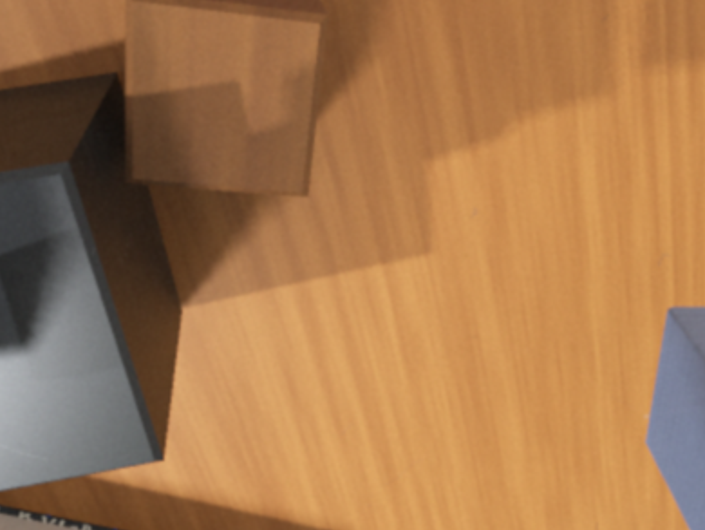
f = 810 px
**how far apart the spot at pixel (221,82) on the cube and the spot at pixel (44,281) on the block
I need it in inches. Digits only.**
1.7

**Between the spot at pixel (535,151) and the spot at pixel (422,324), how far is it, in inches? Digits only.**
2

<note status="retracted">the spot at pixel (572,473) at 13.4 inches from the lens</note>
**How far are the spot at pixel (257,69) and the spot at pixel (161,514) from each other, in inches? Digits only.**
5.2

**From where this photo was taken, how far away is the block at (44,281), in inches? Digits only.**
4.8

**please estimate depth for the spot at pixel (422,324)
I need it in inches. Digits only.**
7.9

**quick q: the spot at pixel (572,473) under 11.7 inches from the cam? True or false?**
true

